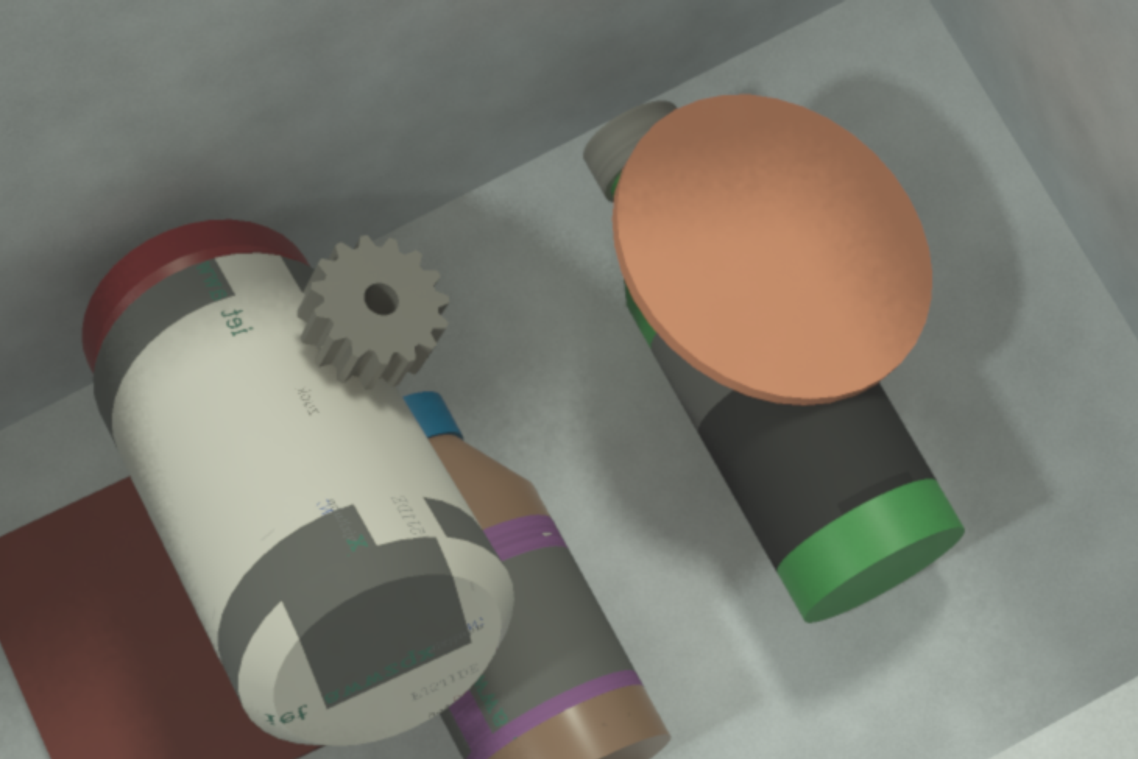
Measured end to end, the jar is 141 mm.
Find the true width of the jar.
Approximately 65 mm
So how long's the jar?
141 mm
